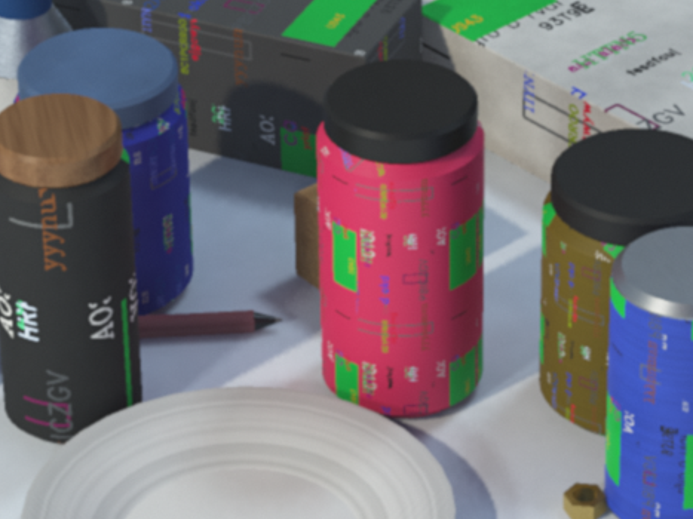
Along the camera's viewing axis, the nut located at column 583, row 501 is 1.56 meters out.
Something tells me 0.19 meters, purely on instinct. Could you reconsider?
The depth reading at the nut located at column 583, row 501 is 1.56 meters.
